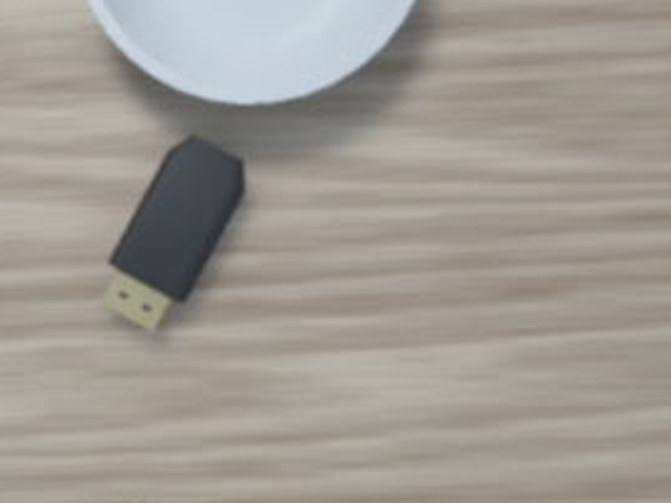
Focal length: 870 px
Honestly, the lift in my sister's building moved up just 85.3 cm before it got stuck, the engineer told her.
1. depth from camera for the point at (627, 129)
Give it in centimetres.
21.9cm
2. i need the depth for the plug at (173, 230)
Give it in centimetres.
19.7cm
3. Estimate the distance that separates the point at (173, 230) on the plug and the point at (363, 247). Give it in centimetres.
4.6cm
